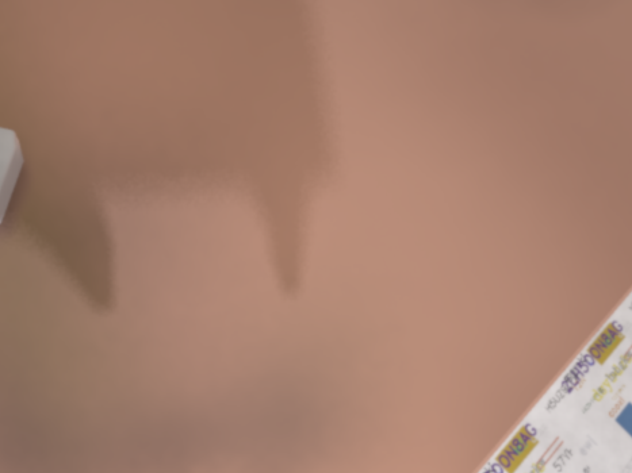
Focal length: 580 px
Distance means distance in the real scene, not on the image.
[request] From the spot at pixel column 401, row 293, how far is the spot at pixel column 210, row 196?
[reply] Straight line: 7.5 cm.
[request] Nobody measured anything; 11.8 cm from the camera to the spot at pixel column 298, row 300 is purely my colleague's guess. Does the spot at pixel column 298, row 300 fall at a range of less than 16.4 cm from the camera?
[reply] no
